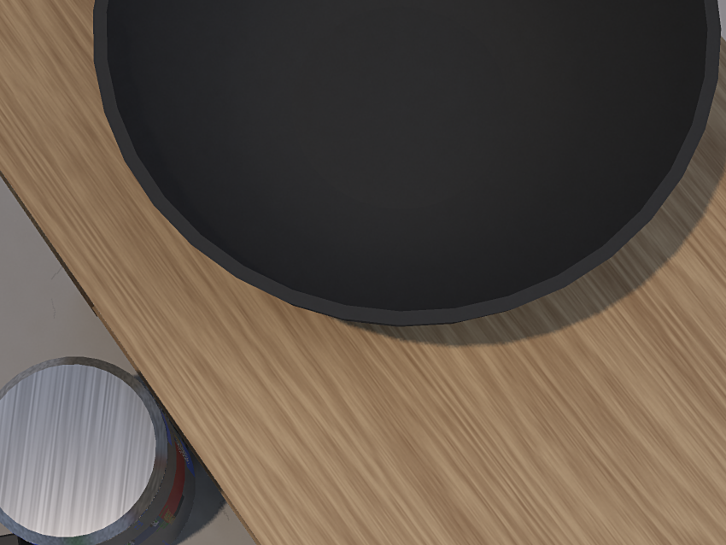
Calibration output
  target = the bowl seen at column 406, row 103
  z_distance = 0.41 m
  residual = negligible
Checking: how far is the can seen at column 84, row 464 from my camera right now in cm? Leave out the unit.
60.7
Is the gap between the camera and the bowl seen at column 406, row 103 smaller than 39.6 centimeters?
No
